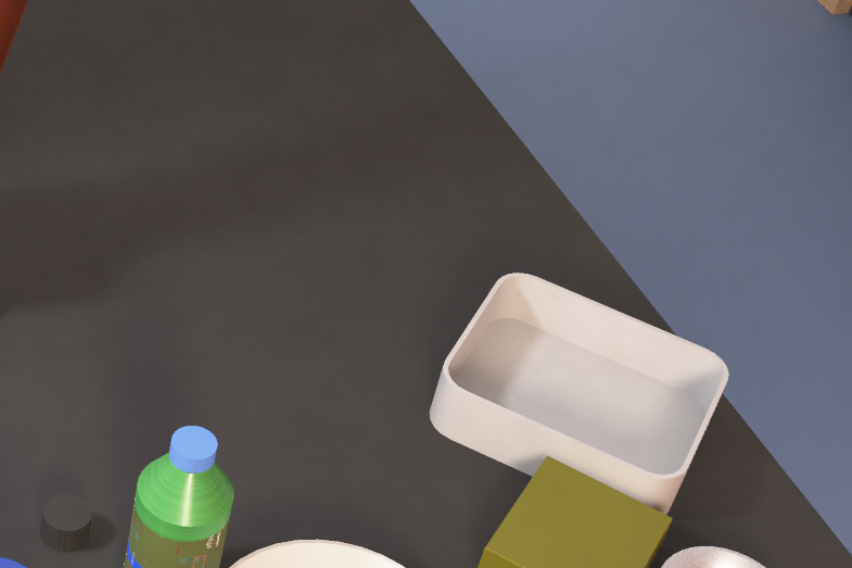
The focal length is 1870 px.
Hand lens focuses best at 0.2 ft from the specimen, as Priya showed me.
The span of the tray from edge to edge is 0.7 ft.
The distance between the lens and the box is 4.4 ft.
